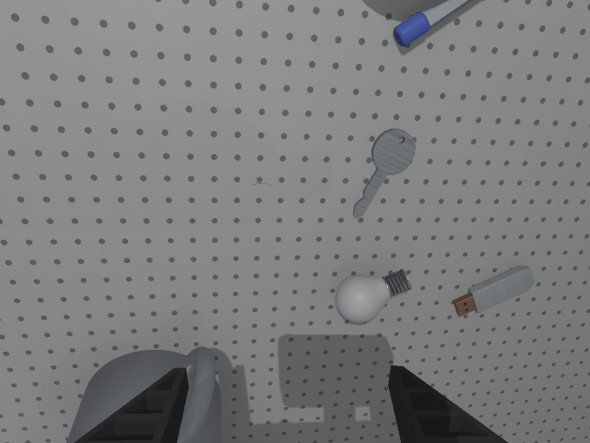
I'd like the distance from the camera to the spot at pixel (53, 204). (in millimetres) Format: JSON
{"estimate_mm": 227}
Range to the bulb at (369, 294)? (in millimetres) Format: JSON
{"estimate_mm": 251}
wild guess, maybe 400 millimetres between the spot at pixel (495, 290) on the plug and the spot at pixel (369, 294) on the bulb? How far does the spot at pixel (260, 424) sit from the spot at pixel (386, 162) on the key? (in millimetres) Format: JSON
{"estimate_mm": 204}
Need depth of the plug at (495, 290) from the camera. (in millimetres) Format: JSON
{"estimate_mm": 288}
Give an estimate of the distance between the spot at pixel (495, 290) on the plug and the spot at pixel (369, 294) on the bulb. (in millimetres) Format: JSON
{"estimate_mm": 96}
